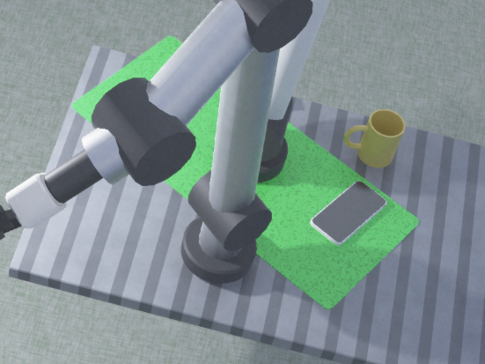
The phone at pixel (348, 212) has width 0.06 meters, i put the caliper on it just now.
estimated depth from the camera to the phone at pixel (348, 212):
1.96 meters
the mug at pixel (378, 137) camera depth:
1.98 meters
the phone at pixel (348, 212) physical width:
0.06 meters
